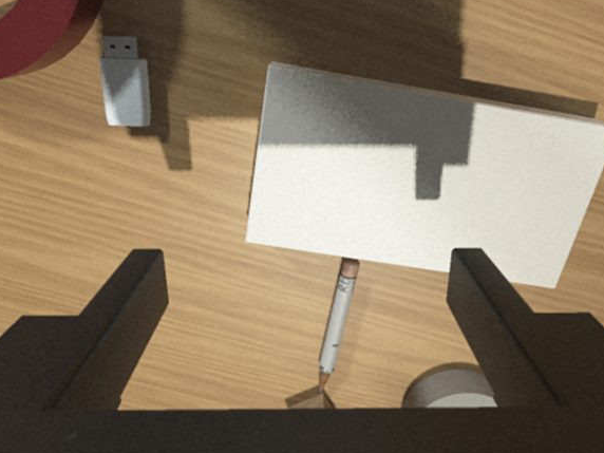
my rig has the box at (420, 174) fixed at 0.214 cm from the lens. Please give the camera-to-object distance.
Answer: That 0.214 cm doesn't fit this picture. I'd estimate 0.214 m.
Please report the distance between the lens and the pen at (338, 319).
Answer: 0.257 m
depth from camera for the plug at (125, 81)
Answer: 0.214 m
